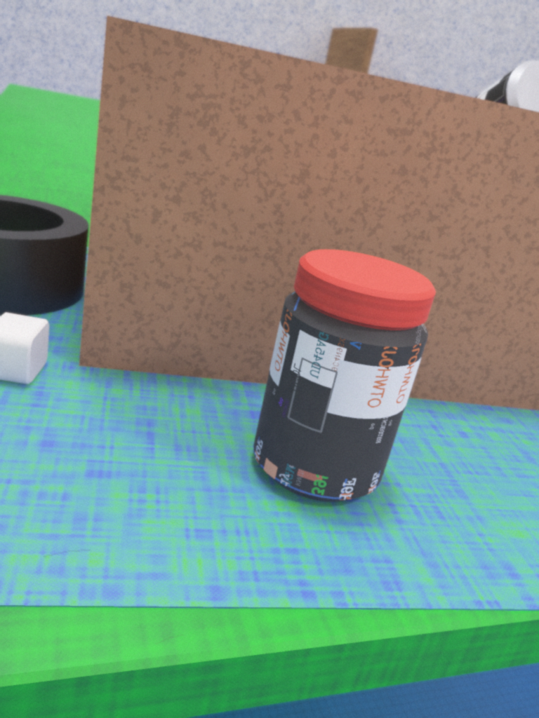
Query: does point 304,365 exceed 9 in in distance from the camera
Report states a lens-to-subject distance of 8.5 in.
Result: No
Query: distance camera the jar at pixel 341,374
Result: 8.3 in
